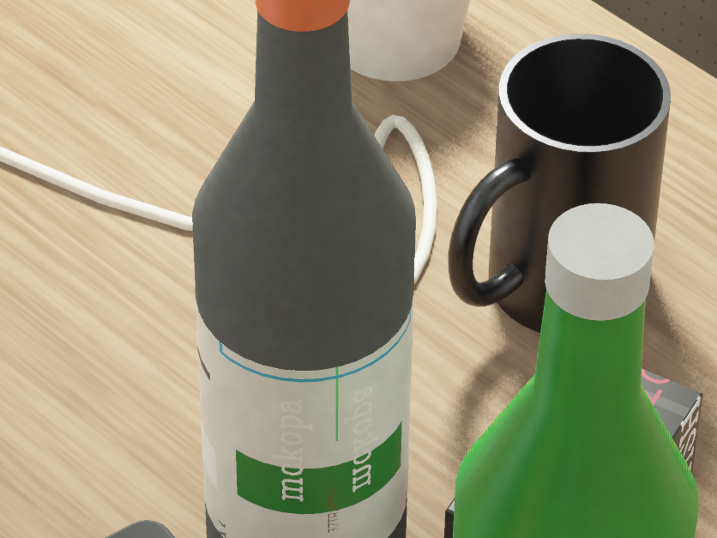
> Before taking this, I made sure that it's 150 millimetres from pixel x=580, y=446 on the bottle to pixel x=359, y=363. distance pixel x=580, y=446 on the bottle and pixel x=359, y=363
150 millimetres
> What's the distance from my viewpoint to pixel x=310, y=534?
1089 millimetres
